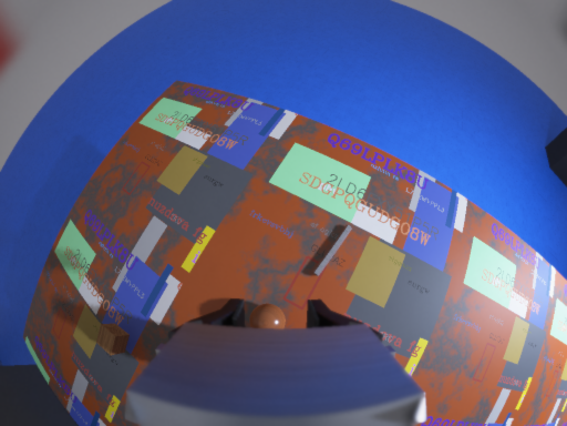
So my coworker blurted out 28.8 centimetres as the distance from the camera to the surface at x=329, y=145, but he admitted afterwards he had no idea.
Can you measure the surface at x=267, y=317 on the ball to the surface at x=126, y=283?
About 22.1 centimetres
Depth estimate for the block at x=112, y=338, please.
About 21.3 centimetres
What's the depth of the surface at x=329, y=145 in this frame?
About 33.8 centimetres
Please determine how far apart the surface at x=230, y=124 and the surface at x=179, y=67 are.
About 185.7 centimetres
